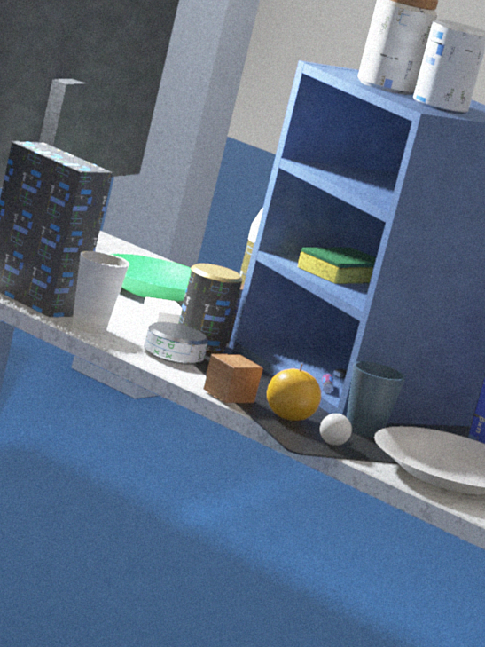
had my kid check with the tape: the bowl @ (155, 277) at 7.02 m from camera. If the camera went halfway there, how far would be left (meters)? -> 3.51 m
